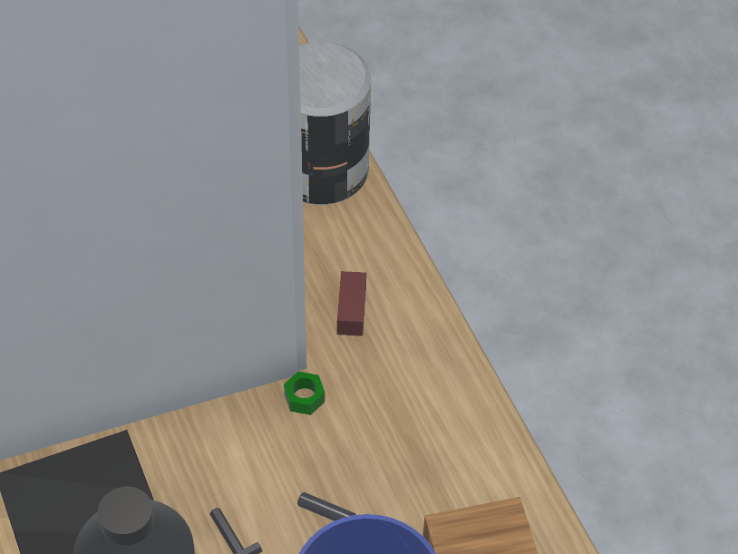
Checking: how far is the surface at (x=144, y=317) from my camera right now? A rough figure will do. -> 105 cm
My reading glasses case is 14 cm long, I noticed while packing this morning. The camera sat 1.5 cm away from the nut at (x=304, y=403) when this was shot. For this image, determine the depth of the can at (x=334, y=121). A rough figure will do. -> 117 cm
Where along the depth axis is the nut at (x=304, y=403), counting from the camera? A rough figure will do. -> About 113 cm, going by the photo. Is 1.5 cm a typo?
